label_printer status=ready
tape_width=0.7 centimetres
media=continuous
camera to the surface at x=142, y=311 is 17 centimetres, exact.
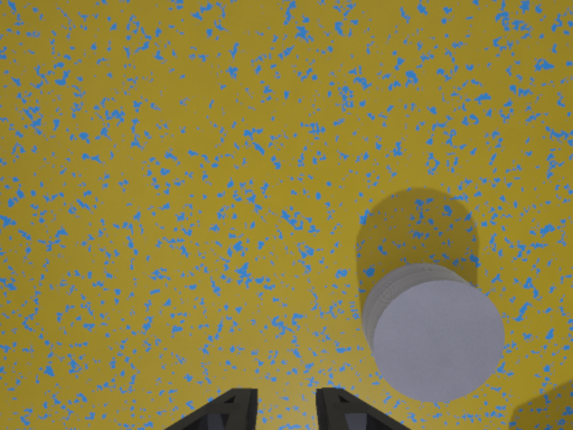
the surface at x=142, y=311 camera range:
17 centimetres
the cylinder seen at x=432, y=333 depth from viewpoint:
15 centimetres
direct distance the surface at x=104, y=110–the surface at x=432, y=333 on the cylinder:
16 centimetres
